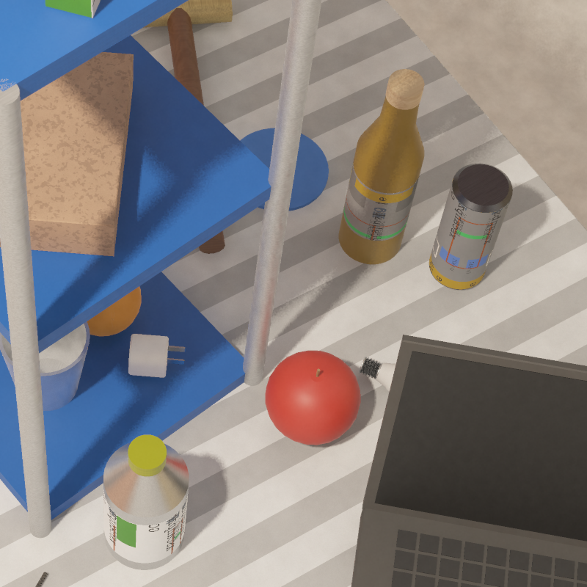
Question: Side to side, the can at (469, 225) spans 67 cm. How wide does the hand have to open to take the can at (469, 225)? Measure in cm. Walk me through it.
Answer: 67 cm can't be right, so I'll go by the picture.
Distance ~ 147.6 cm
Edges: (442, 217), (497, 235)
Span in the image = sqrt((497 - 442)**2 + (235 - 217)**2) = 58 px
Focal length ~ 1660 px
Real span = distance * span in the image / focal length = 147.6 * 58 / 1660 = 5.2 cm
